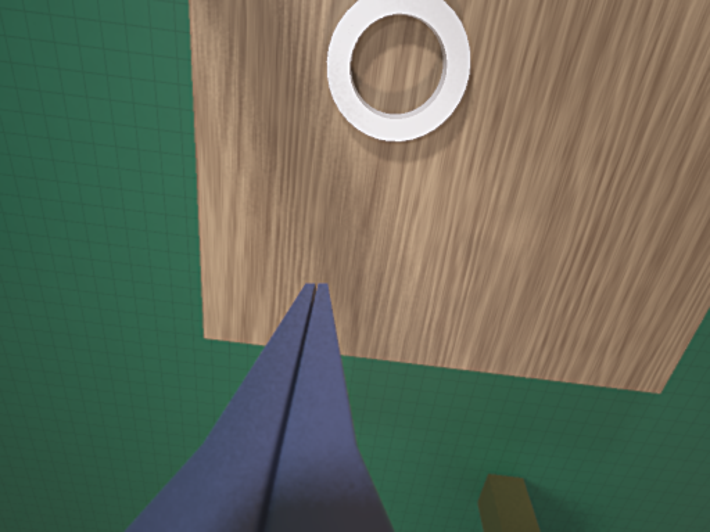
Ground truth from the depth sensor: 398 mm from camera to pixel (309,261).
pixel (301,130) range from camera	347 mm
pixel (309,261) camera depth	398 mm
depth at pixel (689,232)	371 mm
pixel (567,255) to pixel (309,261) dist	219 mm
